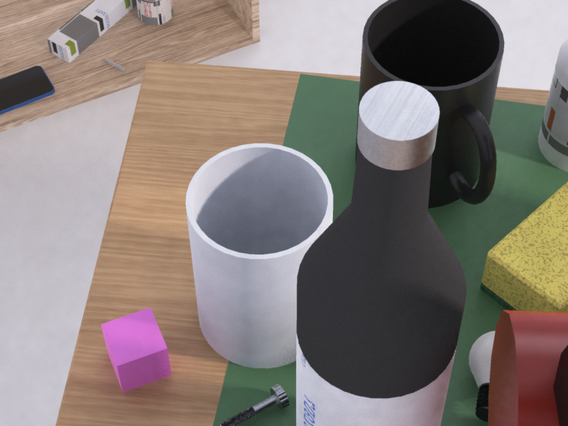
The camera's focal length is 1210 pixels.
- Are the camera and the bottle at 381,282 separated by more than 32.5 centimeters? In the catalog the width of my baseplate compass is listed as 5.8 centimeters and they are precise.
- yes
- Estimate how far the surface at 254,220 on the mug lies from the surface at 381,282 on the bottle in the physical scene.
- 24.8 centimeters
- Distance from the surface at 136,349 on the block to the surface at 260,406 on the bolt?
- 7.9 centimeters
